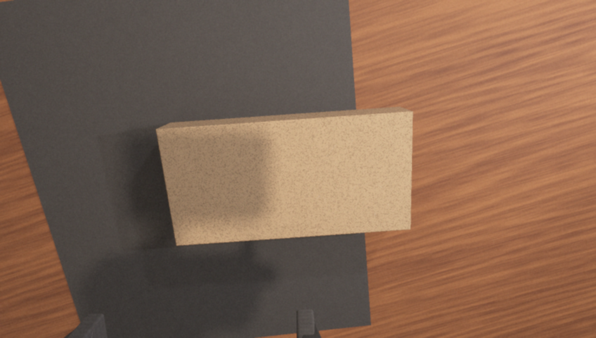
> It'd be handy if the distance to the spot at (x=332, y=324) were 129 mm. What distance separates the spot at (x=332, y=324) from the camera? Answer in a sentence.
The distance between the lens and the spot at (x=332, y=324) is 405 mm.
